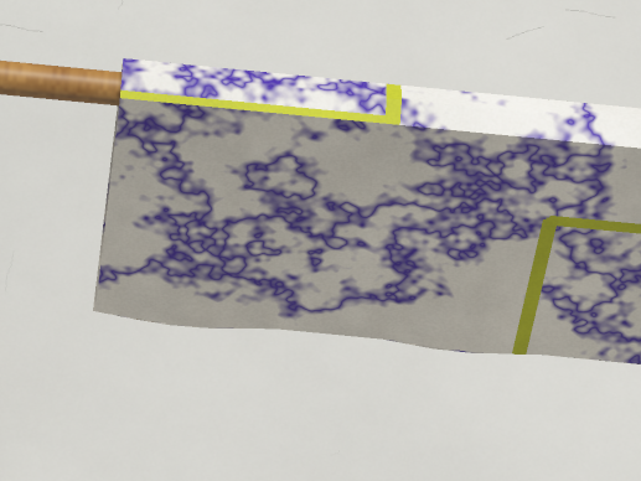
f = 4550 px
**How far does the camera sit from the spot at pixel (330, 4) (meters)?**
1.389 metres

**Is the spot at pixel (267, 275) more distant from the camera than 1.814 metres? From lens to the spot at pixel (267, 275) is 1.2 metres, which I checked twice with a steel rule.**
no

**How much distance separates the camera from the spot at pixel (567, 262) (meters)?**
1.192 metres

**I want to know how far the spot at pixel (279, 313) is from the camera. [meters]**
1.213 metres

